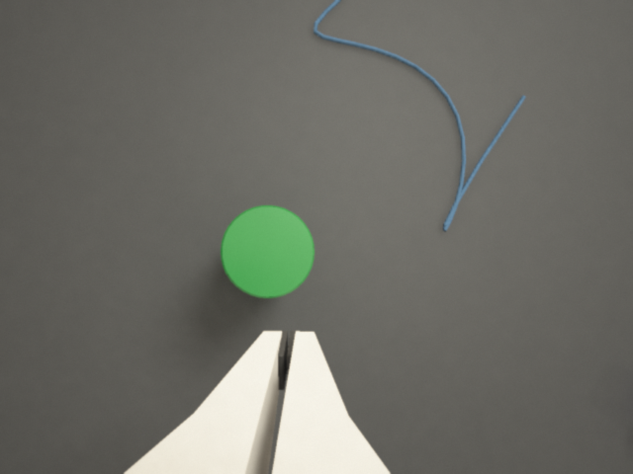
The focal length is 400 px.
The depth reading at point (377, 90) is 0.305 m.
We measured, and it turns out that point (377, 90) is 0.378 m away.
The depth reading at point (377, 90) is 0.378 m.
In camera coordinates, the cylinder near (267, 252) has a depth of 0.245 m.
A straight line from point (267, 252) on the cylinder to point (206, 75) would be 0.193 m long.
